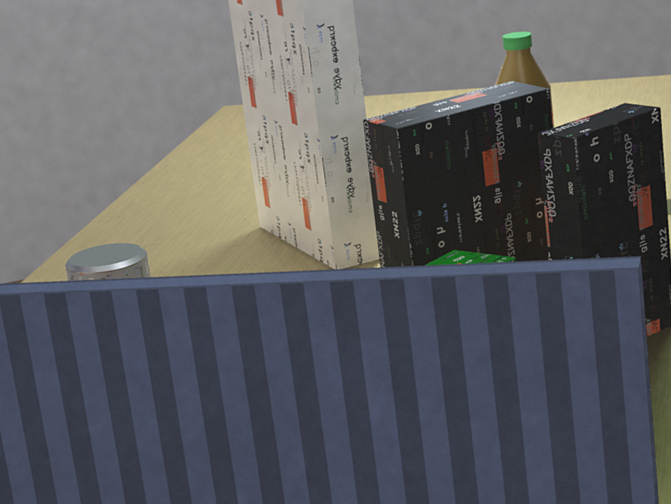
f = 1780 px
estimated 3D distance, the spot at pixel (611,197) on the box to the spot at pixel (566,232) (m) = 0.05
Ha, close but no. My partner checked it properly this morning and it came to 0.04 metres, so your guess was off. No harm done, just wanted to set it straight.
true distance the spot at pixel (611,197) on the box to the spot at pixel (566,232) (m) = 0.04
